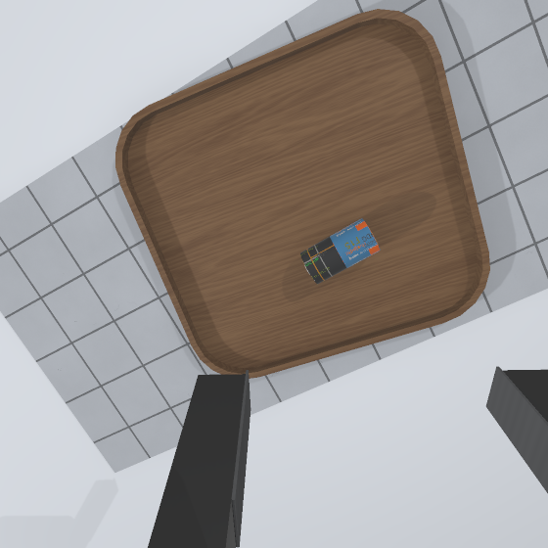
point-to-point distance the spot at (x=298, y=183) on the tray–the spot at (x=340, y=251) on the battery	6cm
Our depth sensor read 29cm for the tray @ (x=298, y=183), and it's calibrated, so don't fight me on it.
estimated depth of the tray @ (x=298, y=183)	29cm
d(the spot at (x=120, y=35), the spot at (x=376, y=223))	24cm
